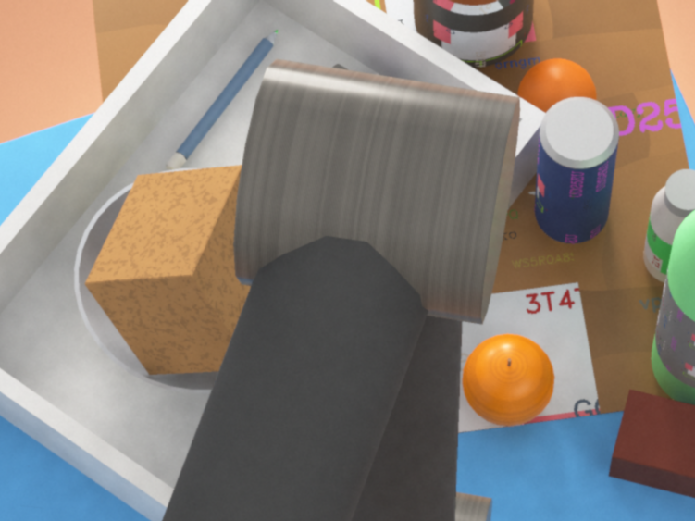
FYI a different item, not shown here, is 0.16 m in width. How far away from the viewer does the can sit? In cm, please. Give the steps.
True size ≈ 5.1 cm
Edge pixels: (538, 167), (614, 173)
Size in the image = √((614 - 538)² + (173 - 167)²) = 76 px
Focal length ≈ 2500 px
Distance = focal length · true size / size in the image = 2500 · 5.1 / 76 = 167.8 cm
